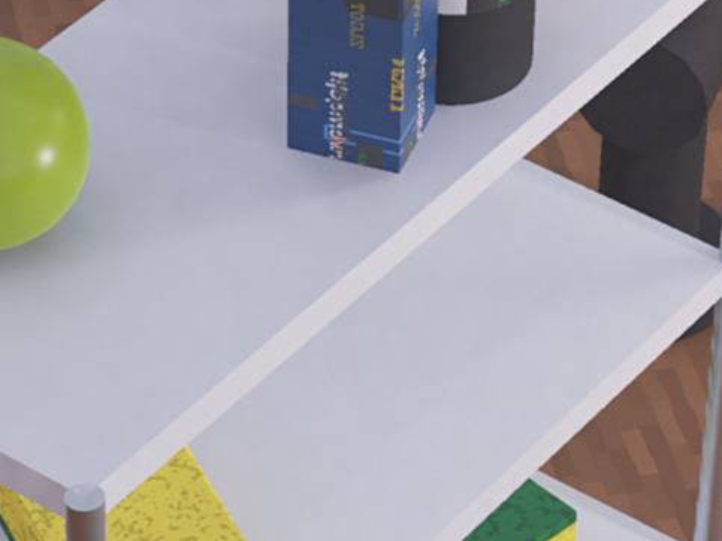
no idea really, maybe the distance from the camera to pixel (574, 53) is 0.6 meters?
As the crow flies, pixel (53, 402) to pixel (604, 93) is 0.5 meters.
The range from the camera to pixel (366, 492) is 1.6 meters.
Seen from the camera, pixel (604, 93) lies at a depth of 1.8 meters.
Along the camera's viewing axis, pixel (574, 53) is 1.5 meters out.
